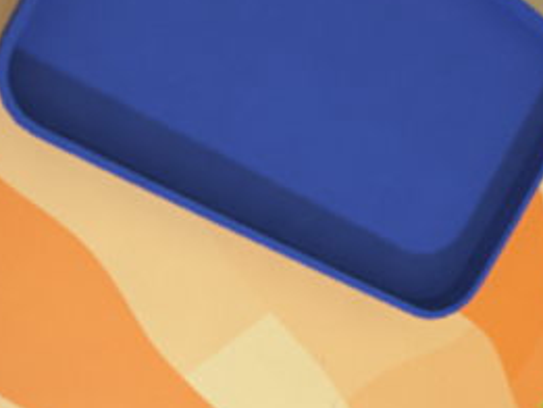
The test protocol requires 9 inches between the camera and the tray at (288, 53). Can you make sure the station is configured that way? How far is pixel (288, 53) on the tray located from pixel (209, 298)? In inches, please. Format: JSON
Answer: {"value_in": 4}
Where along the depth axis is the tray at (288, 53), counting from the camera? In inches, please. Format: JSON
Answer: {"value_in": 12.4}
